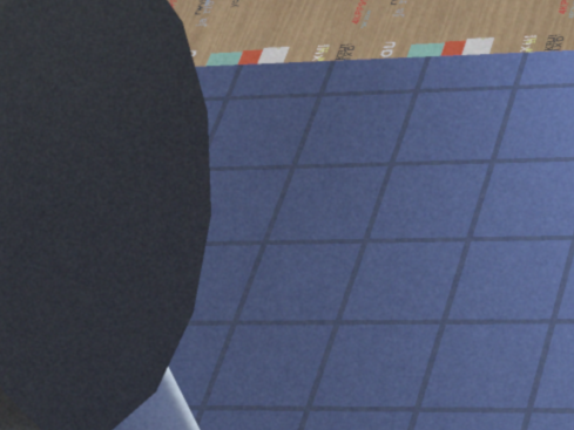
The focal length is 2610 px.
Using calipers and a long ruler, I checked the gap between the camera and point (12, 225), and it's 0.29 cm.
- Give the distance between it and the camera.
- About 35.2 cm, going by the photo. Is 0.29 cm a typo?
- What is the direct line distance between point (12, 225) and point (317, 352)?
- Around 25.3 cm
